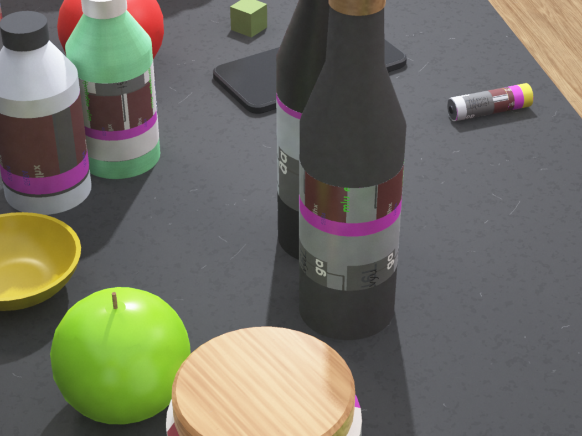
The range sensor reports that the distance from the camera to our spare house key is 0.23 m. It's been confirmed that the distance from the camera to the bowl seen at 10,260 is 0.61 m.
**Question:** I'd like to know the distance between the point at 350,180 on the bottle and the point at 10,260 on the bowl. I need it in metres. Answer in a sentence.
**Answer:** The Euclidean distance from the point at 350,180 on the bottle to the point at 10,260 on the bowl measures 0.191 m.

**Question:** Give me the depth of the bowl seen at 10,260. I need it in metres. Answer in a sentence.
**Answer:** The distance from the camera to the bowl seen at 10,260 is 0.61 m.

